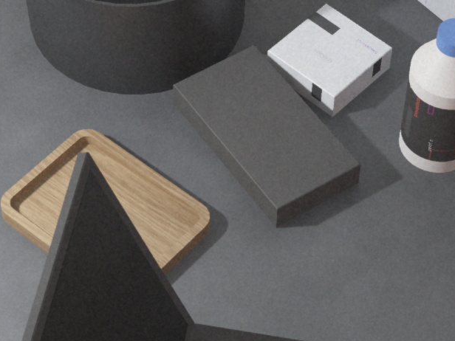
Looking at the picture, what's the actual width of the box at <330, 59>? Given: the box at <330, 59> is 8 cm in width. 8 cm
